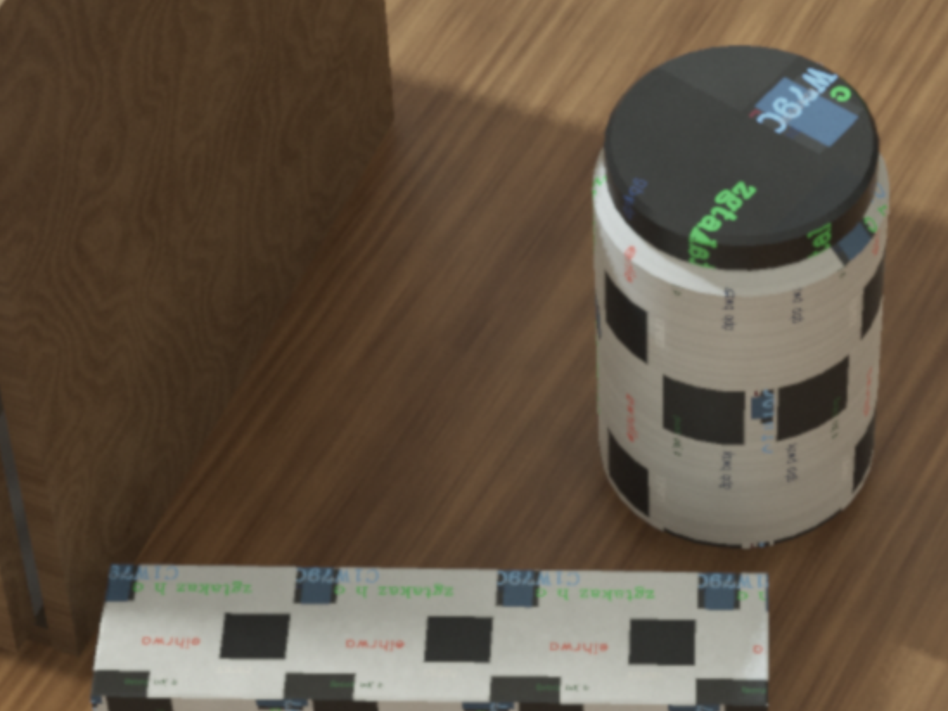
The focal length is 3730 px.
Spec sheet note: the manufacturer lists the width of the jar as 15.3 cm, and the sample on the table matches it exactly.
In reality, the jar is 15.3 cm wide.
